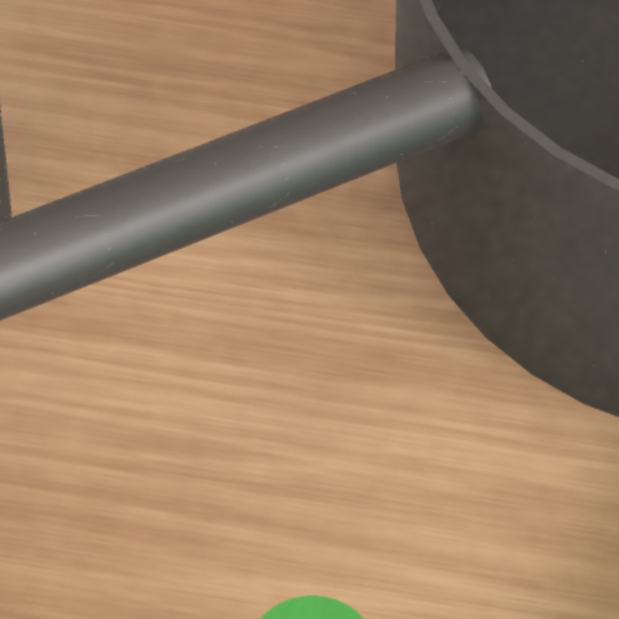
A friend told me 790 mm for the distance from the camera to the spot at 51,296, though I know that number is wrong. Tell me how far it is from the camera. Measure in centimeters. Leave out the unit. 89.4
